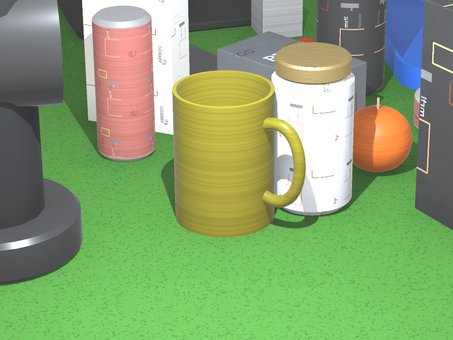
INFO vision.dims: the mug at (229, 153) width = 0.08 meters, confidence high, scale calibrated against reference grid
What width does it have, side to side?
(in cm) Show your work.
Actual size = 8.0 cm (from the question)
No estimate is needed, so the answer is 8.0 cm.
